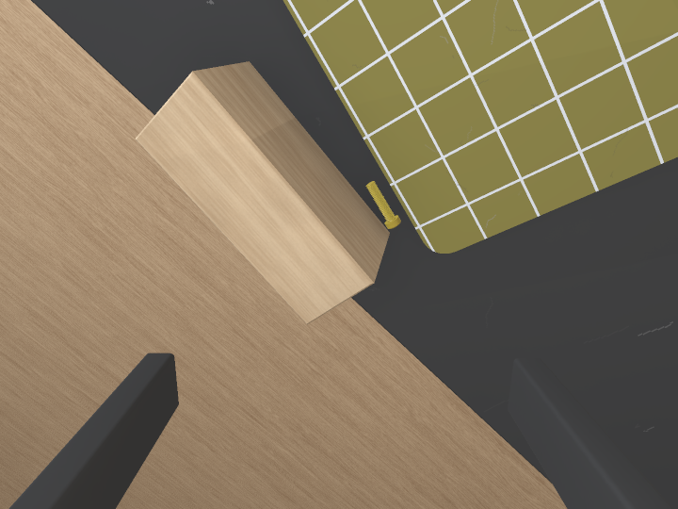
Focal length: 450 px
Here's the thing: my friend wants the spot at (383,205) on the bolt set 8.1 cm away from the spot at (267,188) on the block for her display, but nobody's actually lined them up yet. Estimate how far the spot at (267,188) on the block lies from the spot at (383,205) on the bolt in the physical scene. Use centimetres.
6.6
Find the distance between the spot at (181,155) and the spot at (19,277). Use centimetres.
160.8
